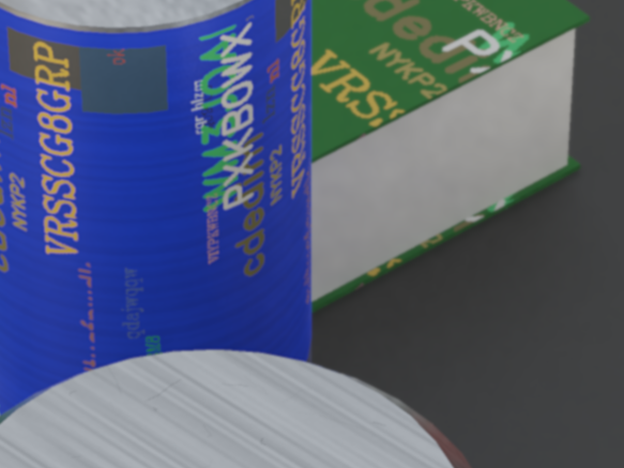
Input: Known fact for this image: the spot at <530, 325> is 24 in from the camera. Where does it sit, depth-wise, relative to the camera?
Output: The stated value is 24 in.
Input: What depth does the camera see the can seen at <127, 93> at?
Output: It's 18.9 in away.
